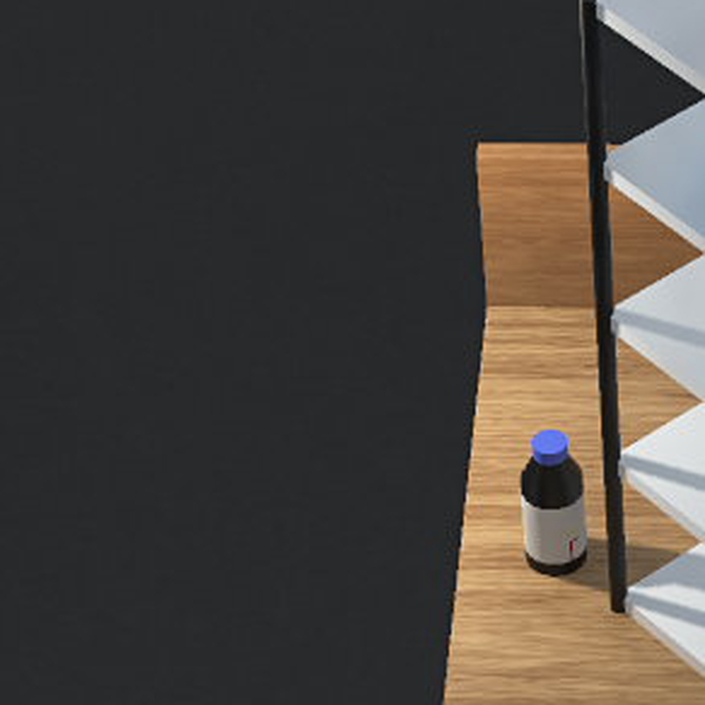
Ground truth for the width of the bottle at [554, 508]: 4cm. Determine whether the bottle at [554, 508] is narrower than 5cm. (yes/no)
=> Yes
